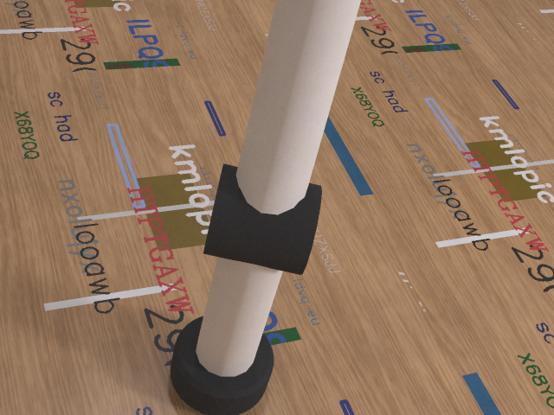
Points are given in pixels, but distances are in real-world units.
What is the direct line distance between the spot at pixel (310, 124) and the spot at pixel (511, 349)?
14.9 inches
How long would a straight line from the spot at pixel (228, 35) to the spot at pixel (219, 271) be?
20.1 inches
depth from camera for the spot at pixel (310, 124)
19.5 inches
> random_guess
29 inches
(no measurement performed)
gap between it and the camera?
19.5 inches
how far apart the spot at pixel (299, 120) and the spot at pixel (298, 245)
3.3 inches
